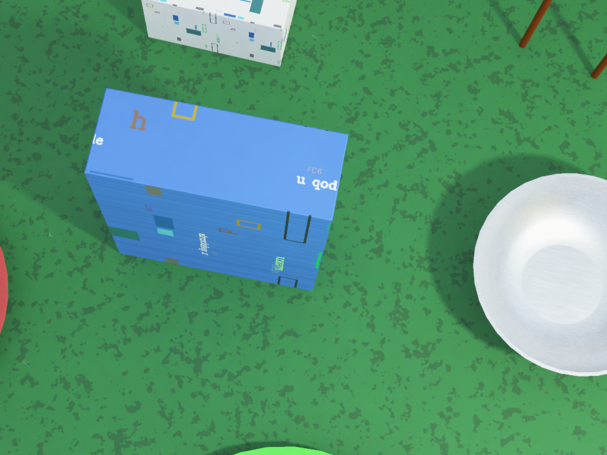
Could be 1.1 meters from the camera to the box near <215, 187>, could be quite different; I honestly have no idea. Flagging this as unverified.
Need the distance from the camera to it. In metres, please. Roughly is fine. About 0.73 meters
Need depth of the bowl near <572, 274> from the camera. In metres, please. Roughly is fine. About 0.96 meters
